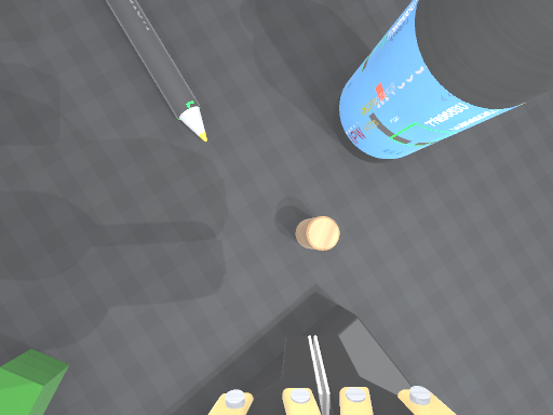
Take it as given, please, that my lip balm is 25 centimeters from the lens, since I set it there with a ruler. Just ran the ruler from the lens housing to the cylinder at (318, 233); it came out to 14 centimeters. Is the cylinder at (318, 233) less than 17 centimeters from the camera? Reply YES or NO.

YES.

